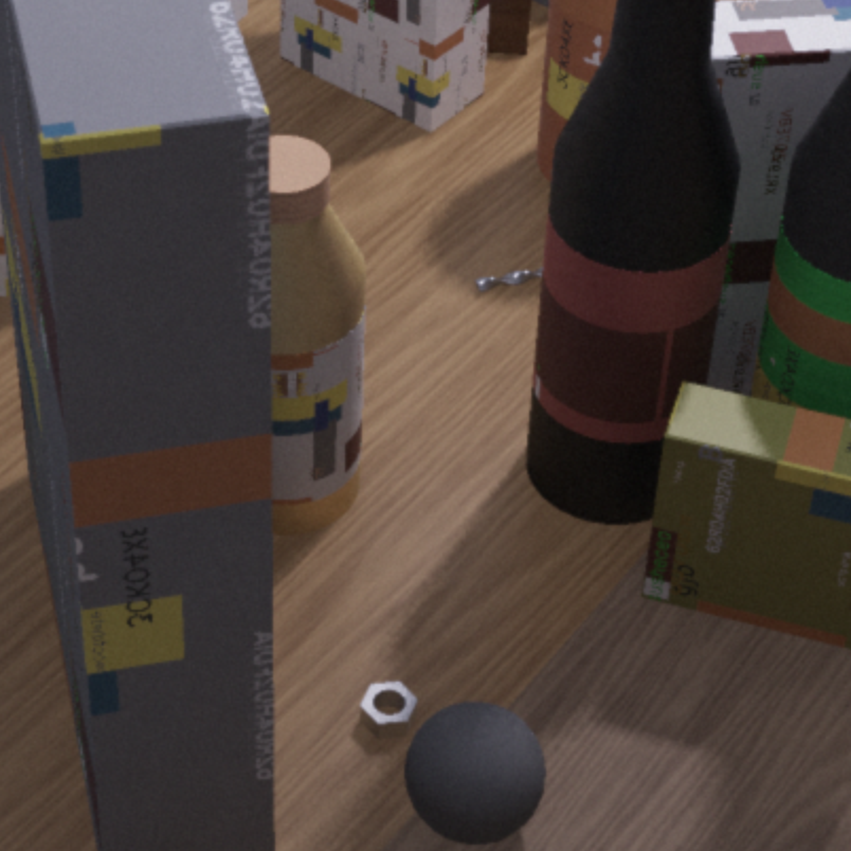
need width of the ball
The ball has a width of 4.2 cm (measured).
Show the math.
Physical size = 4.2 cm, as given
There's nothing to calculate: the width is 4.2 cm.
